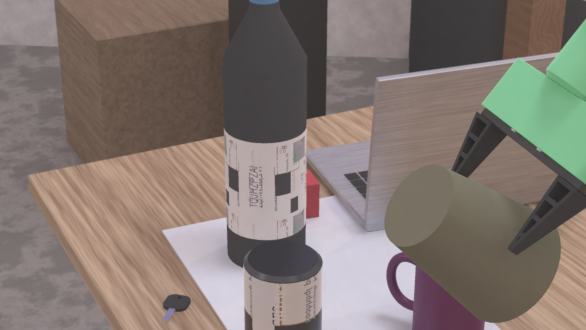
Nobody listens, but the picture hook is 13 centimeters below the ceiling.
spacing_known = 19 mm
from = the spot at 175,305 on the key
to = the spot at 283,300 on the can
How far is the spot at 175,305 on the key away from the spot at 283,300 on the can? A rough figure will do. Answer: Roughly 19 centimeters. The 19 mm figure must have the wrong number or unit.
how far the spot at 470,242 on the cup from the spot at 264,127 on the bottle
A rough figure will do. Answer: approximately 45 centimeters
